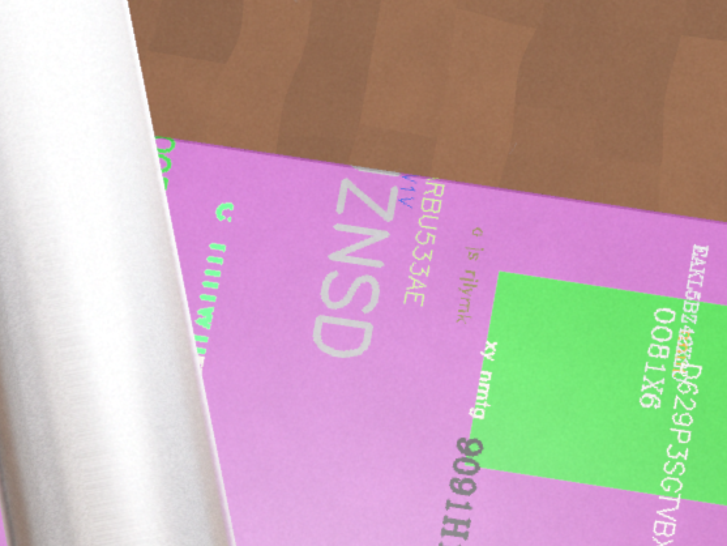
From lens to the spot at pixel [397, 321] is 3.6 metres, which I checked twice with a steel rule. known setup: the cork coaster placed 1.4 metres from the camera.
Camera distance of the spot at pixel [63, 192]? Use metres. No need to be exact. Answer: 3 metres.
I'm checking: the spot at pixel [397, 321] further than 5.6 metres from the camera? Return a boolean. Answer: False
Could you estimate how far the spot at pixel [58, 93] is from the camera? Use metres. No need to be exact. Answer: 3.1 metres.
